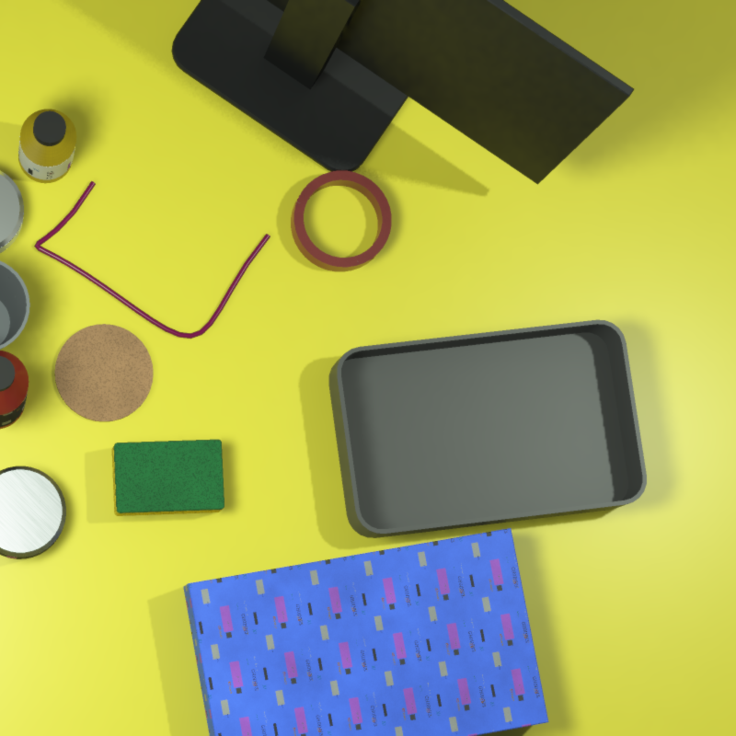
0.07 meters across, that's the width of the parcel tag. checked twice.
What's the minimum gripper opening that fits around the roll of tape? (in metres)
Maybe 0.09 meters.
